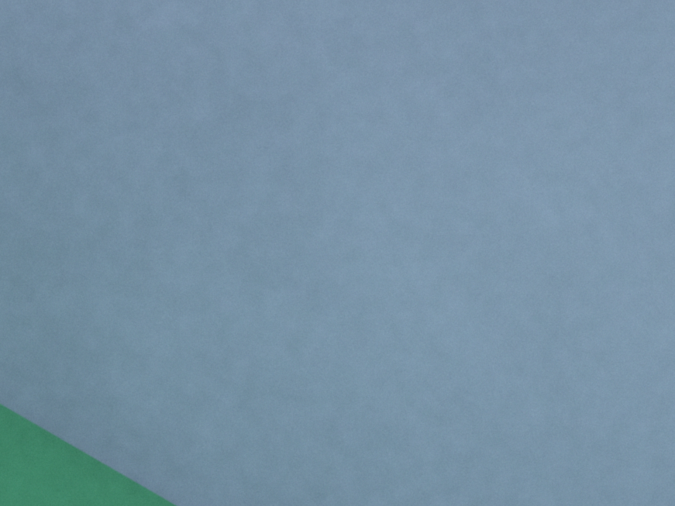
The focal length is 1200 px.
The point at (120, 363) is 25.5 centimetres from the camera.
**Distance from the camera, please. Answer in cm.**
25.5 centimetres

